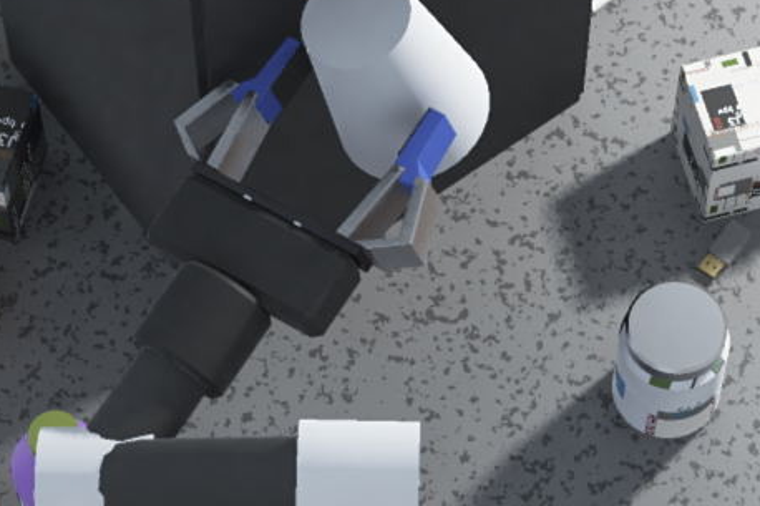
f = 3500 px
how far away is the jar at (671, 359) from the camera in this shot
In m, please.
2.06
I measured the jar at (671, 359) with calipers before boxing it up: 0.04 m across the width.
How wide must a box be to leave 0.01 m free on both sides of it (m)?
0.06
